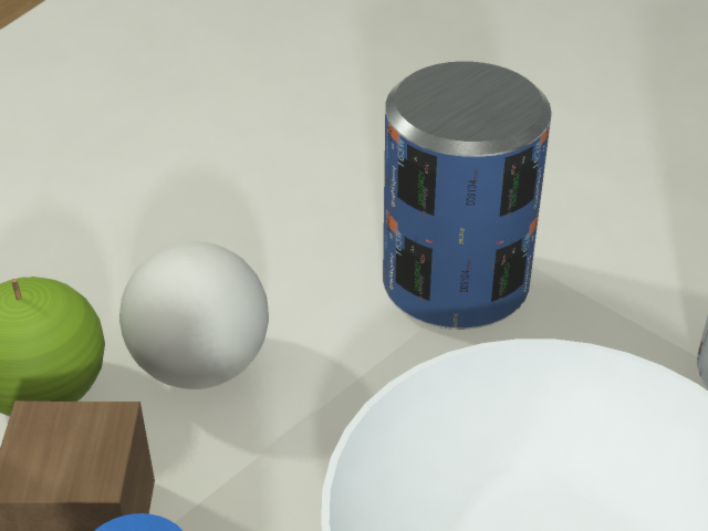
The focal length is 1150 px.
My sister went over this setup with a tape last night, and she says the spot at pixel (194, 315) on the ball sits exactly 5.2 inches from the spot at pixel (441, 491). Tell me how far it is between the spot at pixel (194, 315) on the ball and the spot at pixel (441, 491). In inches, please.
5.2
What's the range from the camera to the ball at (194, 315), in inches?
19.9
